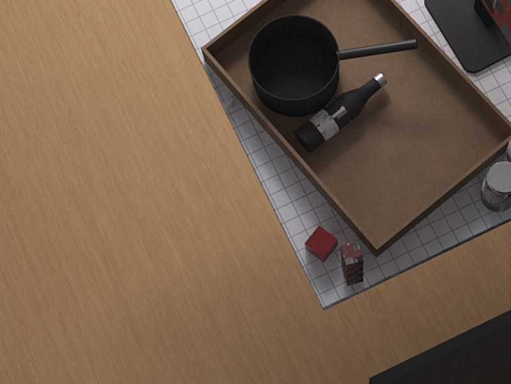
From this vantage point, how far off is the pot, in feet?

That's 9.5 ft.

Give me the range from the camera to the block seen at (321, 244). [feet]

About 9 ft.

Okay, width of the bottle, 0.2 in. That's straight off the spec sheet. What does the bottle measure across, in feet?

About 0.2 ft, going by the photo. Is 0.2 in a typo?

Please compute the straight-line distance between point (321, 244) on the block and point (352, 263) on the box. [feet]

My estimate is 0.6 ft.

